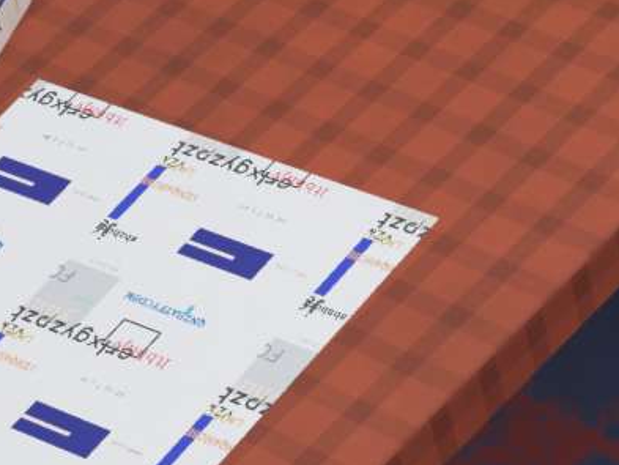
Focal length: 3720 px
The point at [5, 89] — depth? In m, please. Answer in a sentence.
It's roughly 1.58 m from the lens.
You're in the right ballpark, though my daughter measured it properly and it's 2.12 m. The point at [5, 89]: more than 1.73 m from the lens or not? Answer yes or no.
yes
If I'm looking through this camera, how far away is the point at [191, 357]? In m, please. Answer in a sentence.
The depth is 1.93 m.
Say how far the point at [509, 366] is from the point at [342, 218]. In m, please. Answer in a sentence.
I get 0.14 m.
